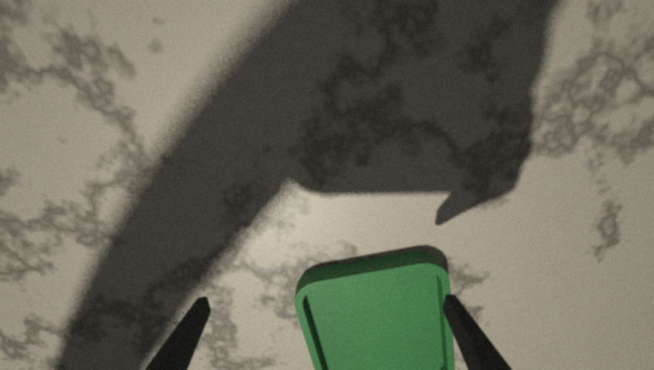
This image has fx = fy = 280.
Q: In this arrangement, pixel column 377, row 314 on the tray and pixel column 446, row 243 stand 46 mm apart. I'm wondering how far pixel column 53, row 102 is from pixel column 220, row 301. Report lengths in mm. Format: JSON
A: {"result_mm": 99}
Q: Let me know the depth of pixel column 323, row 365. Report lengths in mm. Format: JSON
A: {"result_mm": 140}
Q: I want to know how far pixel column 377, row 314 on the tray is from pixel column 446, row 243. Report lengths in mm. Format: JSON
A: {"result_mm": 46}
